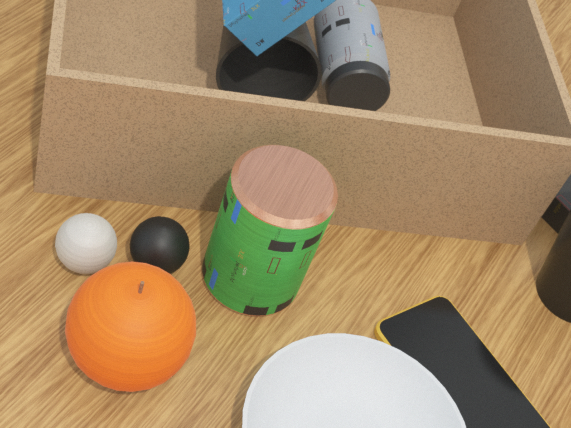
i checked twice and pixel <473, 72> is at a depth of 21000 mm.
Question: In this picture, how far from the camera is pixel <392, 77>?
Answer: 956 mm

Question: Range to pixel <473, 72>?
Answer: 21000 mm can't be right. It looks like about 977 mm.

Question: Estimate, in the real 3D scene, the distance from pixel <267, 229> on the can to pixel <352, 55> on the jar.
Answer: 258 mm

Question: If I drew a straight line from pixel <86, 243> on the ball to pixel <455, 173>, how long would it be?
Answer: 284 mm

